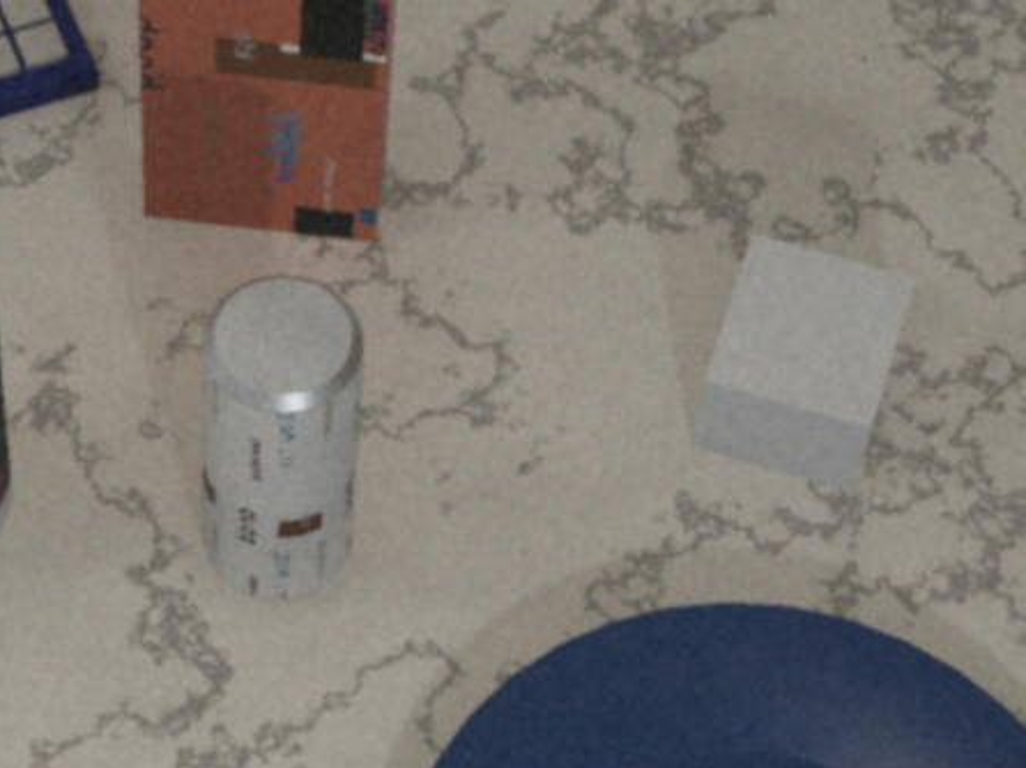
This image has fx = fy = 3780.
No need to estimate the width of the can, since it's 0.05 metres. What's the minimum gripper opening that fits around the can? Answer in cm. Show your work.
Real size ~ 5.0 cm (your figure)
No estimate is needed, so the answer is 5.0 cm.
